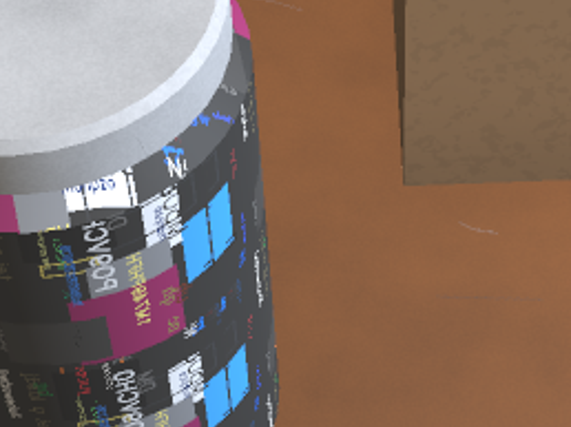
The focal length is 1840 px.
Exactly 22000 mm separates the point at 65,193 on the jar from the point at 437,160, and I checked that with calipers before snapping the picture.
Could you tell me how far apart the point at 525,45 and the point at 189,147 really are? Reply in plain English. Looks like 143 mm.
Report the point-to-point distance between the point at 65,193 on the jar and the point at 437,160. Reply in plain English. Roughly 178 mm. The 22000 mm figure must have the wrong number or unit.
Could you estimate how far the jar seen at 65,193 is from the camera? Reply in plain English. 343 mm or so.
